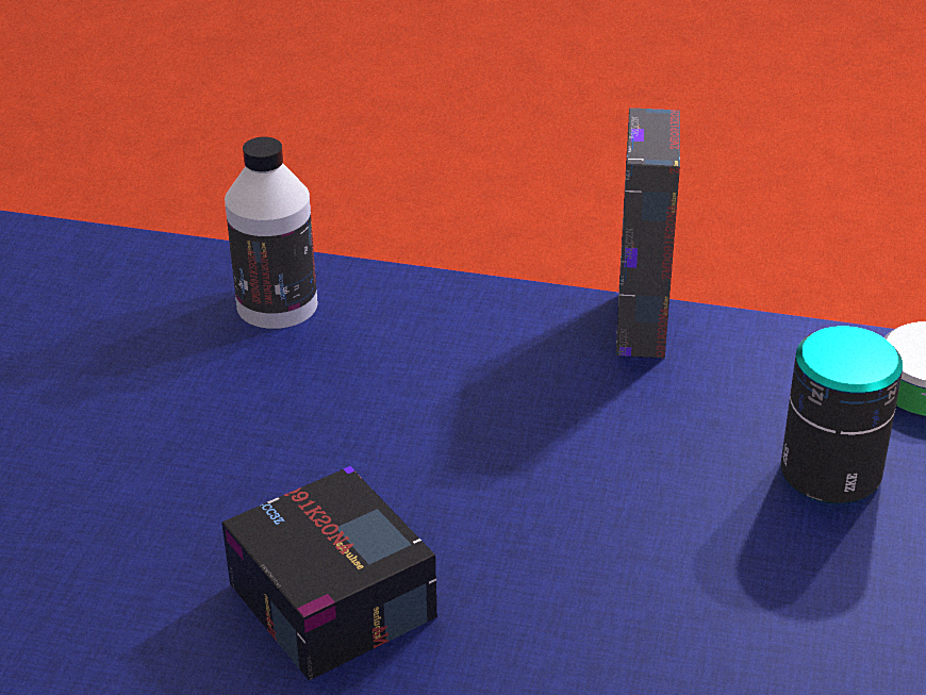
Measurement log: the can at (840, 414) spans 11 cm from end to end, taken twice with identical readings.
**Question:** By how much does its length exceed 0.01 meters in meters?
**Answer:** 0.1 meters

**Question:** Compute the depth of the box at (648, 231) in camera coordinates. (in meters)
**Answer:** approx. 1.15 meters

